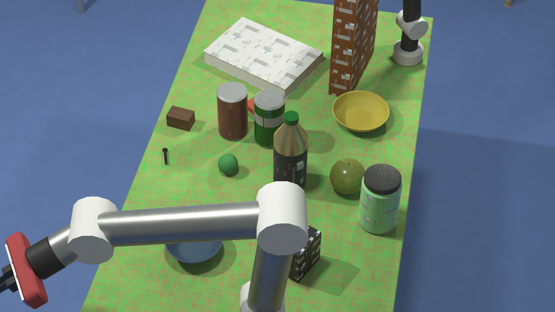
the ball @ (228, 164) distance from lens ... 6.7 ft
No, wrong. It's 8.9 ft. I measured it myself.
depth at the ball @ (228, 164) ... 8.9 ft
